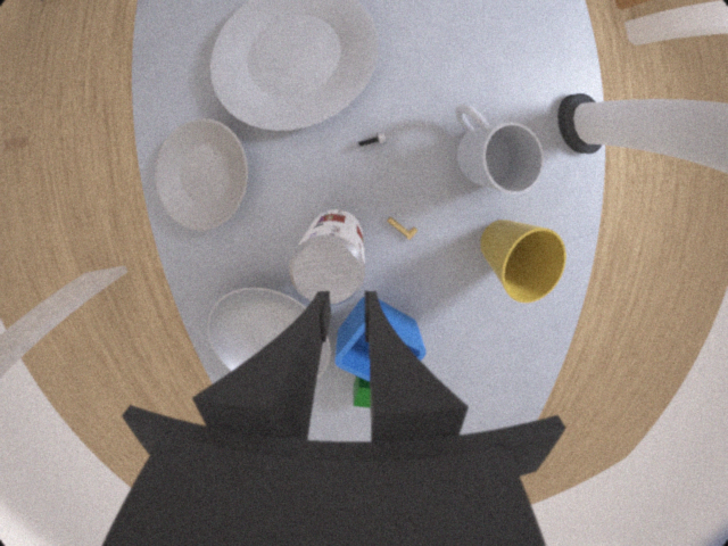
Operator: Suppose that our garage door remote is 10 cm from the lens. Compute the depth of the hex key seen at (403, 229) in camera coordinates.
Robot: roughly 33.9 cm
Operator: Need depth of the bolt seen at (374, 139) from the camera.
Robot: roughly 29.1 cm
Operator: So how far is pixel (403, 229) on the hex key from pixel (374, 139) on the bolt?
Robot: roughly 11.4 cm
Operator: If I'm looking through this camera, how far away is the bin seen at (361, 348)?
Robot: roughly 40.5 cm
